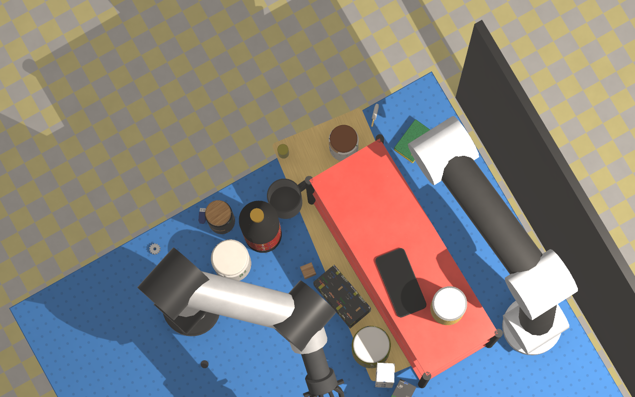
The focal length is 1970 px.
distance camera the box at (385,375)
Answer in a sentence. The distance from the camera to the box at (385,375) is 14.3 feet.
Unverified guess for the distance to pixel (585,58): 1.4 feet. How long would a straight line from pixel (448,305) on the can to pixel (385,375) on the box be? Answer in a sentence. A straight line from pixel (448,305) on the can to pixel (385,375) on the box would be 0.9 feet long.
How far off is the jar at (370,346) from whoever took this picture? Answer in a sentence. The jar at (370,346) is at a depth of 14.6 feet.
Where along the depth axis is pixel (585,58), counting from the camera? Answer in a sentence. The camera depth at pixel (585,58) is 17.4 feet.
